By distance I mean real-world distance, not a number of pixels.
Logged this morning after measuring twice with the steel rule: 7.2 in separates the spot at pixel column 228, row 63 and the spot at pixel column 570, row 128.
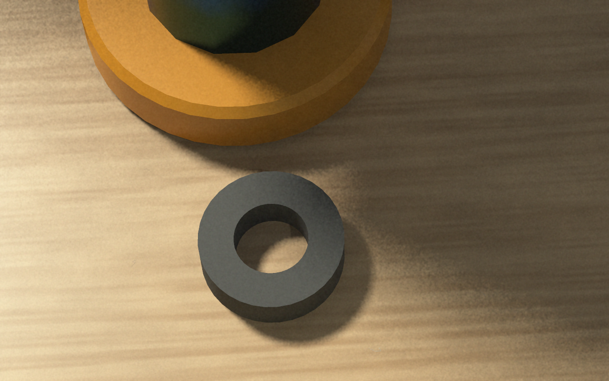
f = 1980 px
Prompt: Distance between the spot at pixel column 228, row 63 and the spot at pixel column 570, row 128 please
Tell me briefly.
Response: Straight line: 7.2 in.

